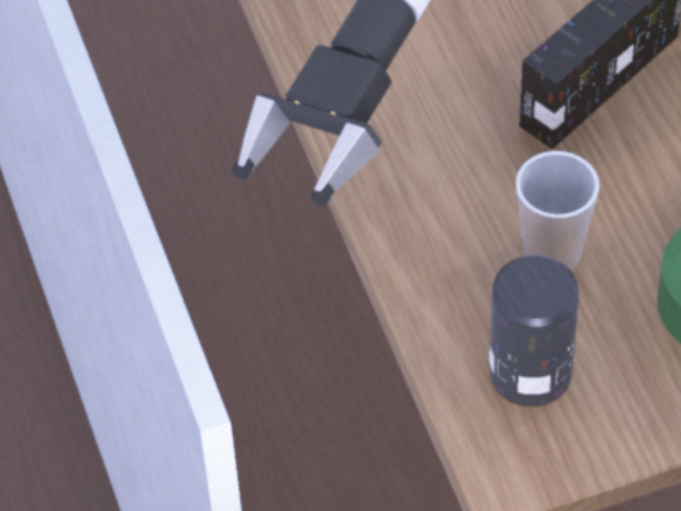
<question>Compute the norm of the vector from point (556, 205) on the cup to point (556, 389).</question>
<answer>0.17 meters.</answer>
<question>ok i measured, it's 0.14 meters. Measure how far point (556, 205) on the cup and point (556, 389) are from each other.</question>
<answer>0.14 meters.</answer>
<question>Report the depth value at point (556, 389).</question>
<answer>1.63 meters.</answer>
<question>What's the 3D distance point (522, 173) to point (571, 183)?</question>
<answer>0.04 meters.</answer>
